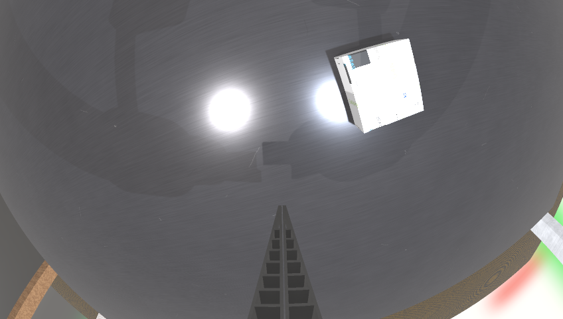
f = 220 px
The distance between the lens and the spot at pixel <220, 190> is 211 mm.
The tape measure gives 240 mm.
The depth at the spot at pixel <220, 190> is 240 mm.
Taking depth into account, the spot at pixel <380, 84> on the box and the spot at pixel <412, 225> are 227 mm apart.
